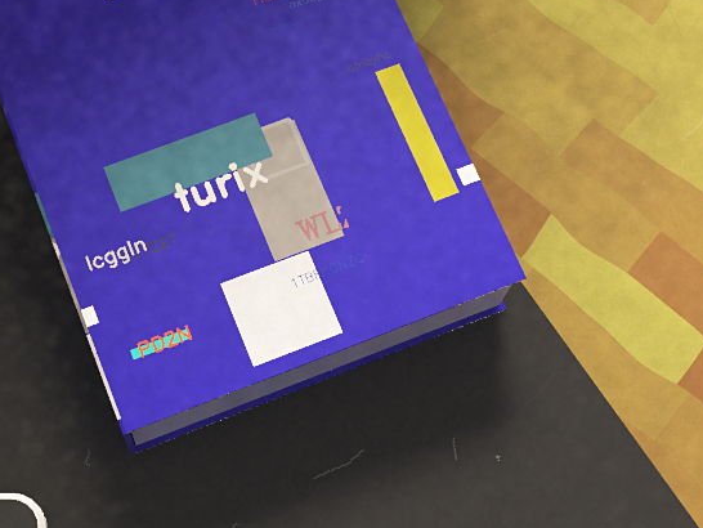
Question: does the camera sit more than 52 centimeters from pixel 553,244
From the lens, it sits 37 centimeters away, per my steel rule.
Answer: no

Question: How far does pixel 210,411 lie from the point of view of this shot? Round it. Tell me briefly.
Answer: Depth: 34 centimeters.

